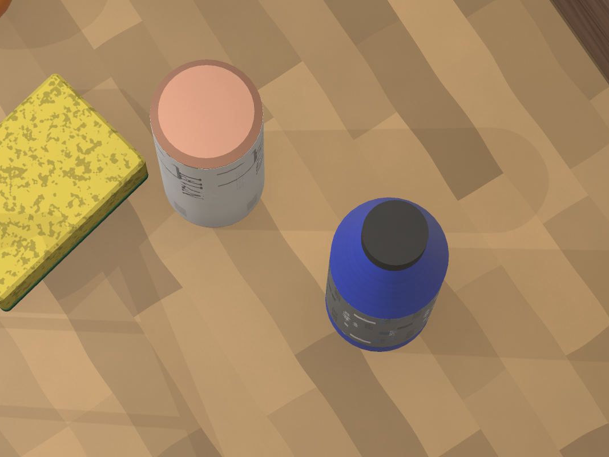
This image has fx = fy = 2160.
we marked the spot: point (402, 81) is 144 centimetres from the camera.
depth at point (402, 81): 144 centimetres.
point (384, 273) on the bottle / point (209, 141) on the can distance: 13 centimetres.
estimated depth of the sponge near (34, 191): 138 centimetres.
